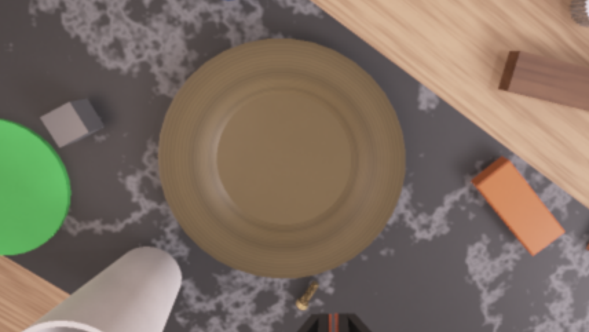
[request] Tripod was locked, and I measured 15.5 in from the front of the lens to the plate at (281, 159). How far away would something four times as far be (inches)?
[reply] 62 in
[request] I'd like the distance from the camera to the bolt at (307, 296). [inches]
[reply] 16.6 in
